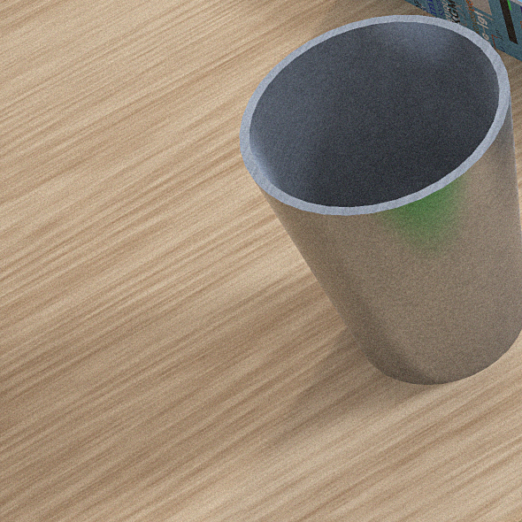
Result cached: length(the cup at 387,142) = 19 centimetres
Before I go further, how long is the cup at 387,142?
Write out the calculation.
Physical span = 19.0 cm (as stated)
There's nothing to calculate: the length is 19.0 cm.
